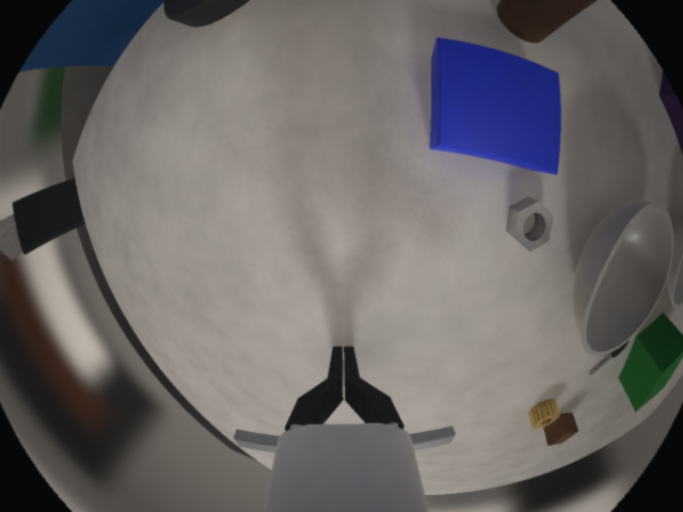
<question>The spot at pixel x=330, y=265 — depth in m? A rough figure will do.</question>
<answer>0.11 m</answer>
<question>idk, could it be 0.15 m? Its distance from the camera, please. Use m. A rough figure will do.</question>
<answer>0.11 m</answer>
